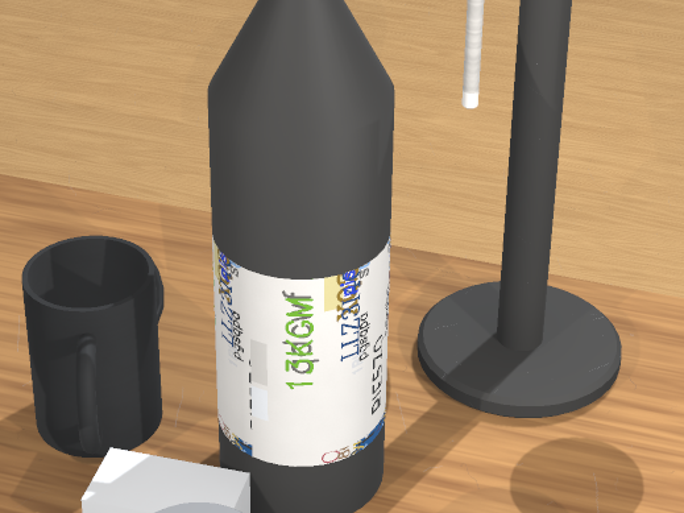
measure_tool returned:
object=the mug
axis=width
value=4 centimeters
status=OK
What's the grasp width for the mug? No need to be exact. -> 4 centimeters
